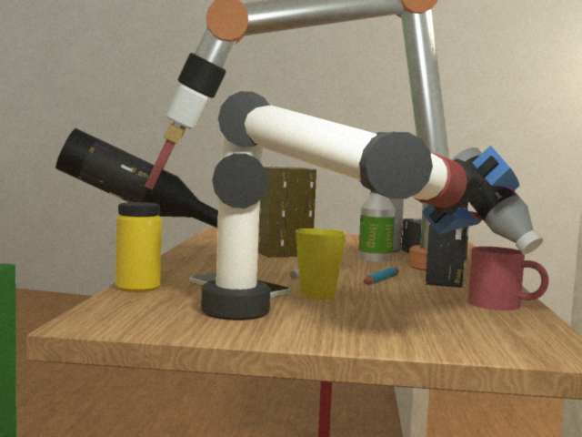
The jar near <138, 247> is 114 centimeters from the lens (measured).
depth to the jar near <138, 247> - 114 centimeters
